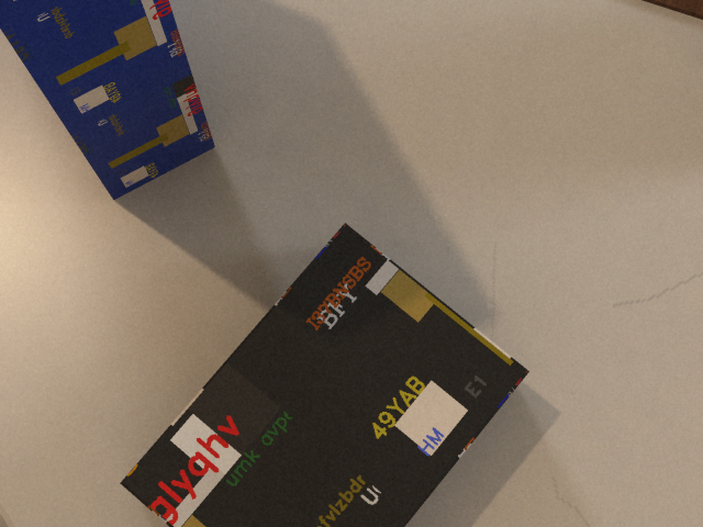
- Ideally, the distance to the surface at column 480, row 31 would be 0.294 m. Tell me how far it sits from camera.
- about 0.366 m
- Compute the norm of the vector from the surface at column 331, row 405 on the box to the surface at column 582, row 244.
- about 0.092 m
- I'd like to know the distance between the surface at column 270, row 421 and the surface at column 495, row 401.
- about 0.059 m
